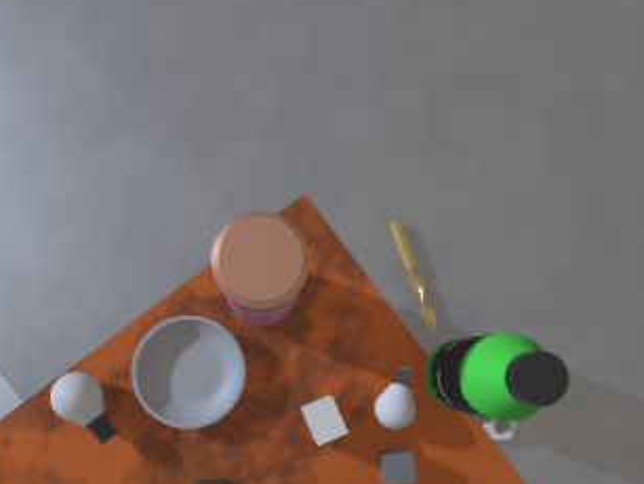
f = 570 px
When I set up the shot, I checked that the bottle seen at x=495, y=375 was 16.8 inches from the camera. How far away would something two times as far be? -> 33.6 inches
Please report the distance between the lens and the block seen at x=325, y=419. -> around 19.9 inches
